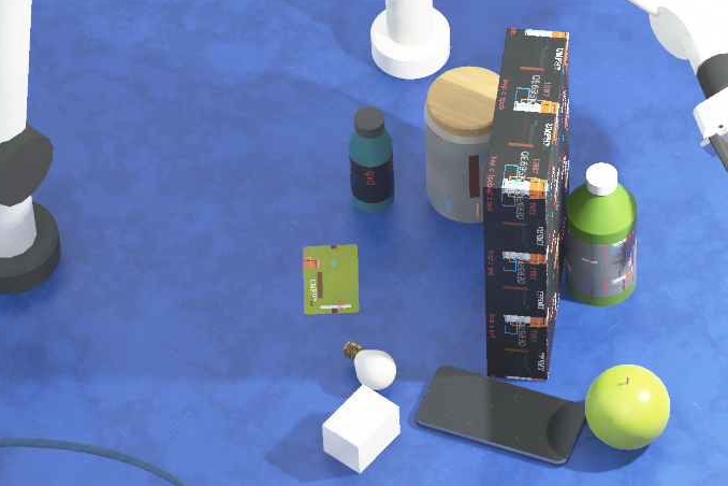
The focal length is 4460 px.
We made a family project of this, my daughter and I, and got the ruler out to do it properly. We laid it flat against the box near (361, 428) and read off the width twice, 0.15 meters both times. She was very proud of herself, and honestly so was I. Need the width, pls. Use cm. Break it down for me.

Real size ≈ 15.0 cm, as given
So the width is 15.0 cm.
